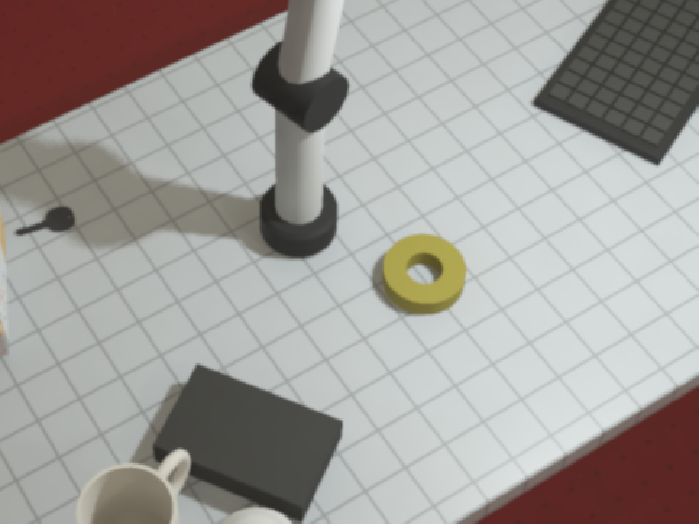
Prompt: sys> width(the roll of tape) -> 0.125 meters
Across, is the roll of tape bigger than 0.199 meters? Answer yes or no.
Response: no

